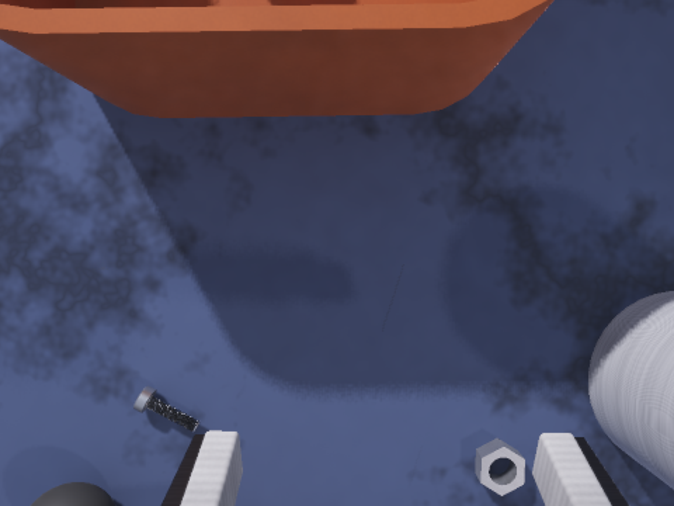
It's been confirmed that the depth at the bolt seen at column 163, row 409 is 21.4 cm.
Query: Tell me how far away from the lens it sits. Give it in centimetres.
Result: 21.4 cm.
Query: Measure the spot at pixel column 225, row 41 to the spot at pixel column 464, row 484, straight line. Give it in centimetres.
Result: 19.8 cm.
